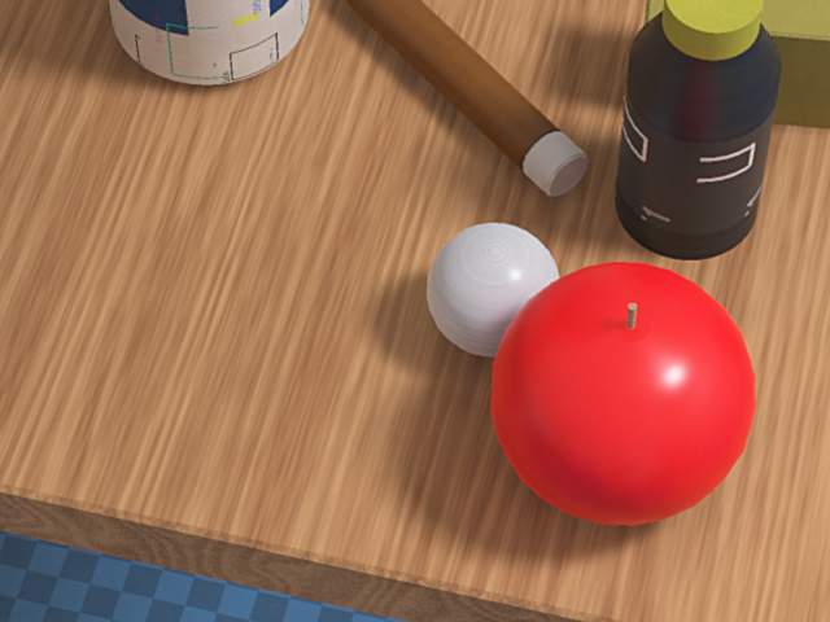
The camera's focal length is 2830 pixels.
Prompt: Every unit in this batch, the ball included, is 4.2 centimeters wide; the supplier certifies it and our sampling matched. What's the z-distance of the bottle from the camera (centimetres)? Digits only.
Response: 89

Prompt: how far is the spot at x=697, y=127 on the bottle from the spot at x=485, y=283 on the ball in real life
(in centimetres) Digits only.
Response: 8.3

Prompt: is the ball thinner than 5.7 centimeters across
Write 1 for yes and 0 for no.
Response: 1

